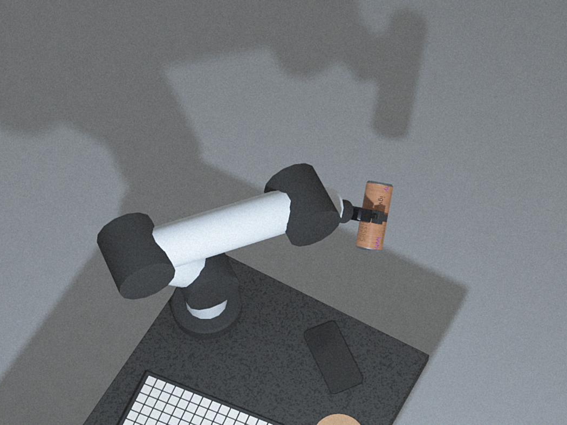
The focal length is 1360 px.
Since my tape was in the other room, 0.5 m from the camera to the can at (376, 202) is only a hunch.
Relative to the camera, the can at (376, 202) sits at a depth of 2.6 m.
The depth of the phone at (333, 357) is 2.6 m.
